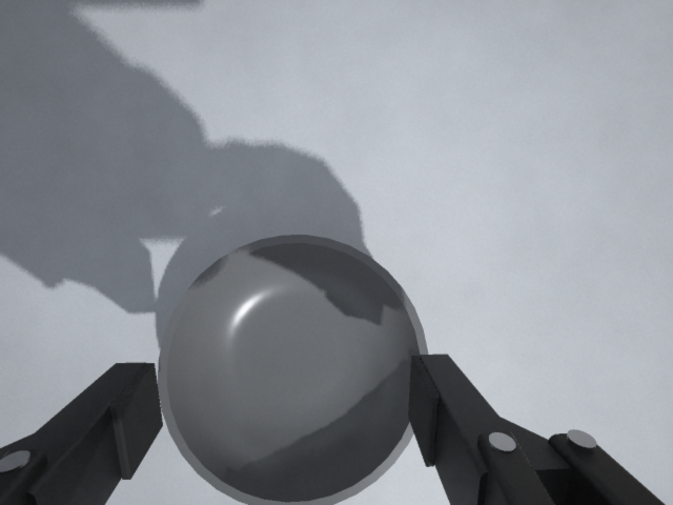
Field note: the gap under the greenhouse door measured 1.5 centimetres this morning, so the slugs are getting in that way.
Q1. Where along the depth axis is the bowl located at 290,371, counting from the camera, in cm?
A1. about 13.9 centimetres

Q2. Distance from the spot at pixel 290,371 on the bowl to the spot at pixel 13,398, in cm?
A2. about 10.6 centimetres

